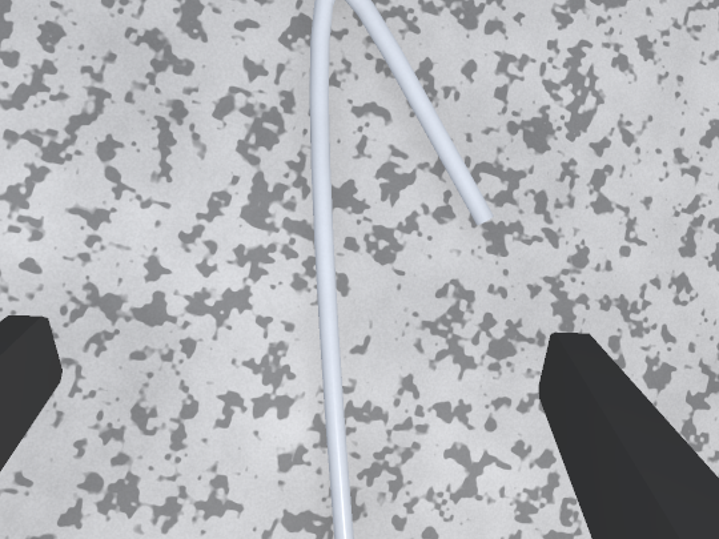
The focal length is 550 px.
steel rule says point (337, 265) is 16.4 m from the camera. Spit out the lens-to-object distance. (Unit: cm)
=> That 16.4 m doesn't fit this picture. I'd estimate 16.4 centimeters.
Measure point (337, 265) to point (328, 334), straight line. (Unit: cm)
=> I get 2.1 centimeters.
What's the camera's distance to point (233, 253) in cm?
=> 15.9 centimeters, roughly.
